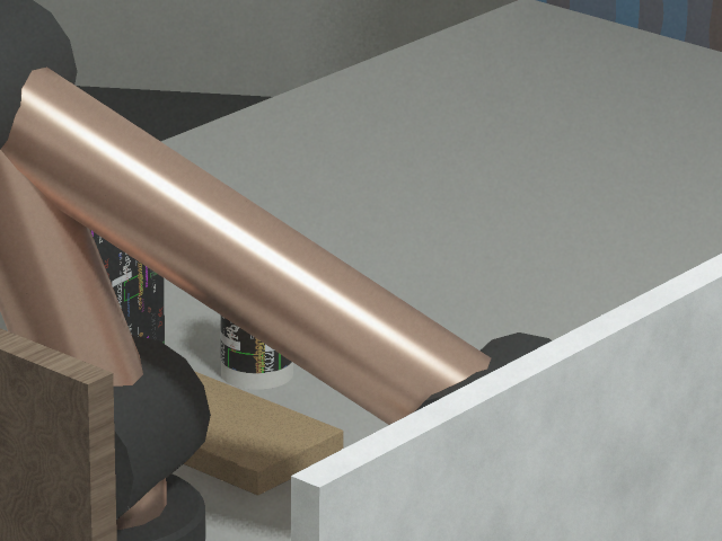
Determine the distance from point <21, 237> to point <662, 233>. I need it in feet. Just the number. 2.8
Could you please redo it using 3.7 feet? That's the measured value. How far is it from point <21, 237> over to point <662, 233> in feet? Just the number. 3.7
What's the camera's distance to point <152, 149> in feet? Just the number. 10.5
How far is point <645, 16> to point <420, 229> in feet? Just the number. 2.6
